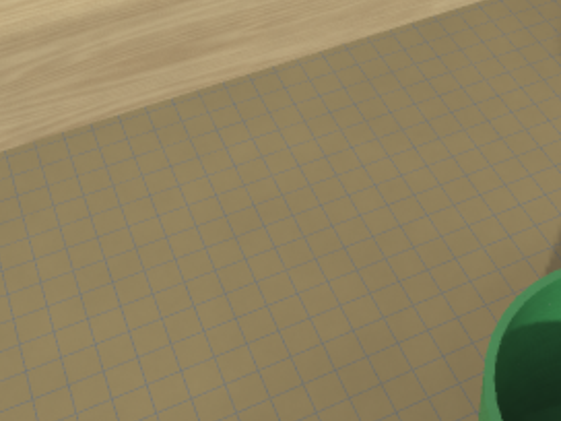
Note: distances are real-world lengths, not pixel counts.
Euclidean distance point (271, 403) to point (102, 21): 51.9 inches
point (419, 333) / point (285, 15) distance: 48.4 inches
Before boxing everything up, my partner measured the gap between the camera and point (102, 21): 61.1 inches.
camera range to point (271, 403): 13.2 inches
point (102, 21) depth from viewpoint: 61.1 inches
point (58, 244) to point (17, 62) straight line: 46.3 inches
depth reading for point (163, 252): 15.5 inches
